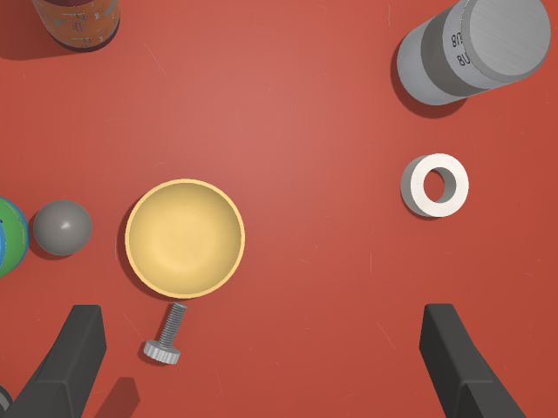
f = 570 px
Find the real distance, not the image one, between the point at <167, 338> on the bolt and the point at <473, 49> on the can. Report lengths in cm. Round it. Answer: Roughly 32 cm
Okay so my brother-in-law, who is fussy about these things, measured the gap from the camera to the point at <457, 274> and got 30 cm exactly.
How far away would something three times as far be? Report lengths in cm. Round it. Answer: 90 cm
